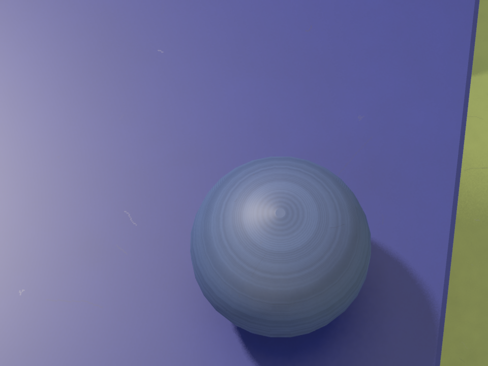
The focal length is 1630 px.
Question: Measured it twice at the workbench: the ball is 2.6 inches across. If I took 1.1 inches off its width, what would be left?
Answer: 1.5 inches

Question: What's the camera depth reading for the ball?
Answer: ~22.6 inches

